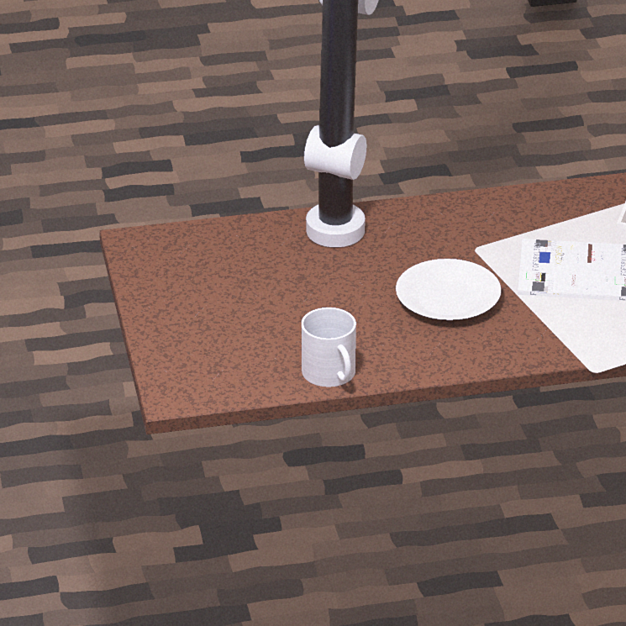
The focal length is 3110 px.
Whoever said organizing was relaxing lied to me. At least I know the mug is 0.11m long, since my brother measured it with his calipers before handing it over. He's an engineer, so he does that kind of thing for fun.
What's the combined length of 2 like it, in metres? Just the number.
0.22

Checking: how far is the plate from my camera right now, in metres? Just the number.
4.49

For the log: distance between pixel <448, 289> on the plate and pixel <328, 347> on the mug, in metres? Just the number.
0.29

